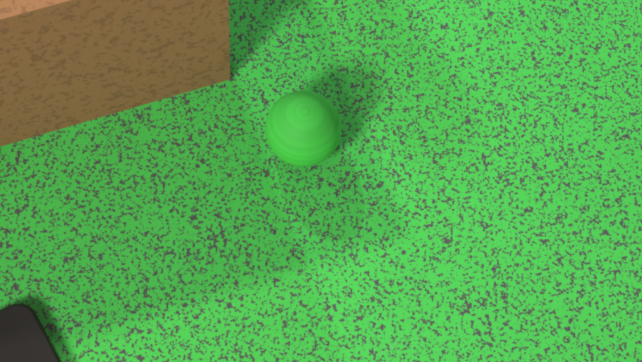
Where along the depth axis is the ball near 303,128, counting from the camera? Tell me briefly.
Maybe 0.717 m.
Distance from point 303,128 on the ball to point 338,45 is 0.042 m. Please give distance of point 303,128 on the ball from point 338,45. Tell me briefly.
The answer is 0.042 m.
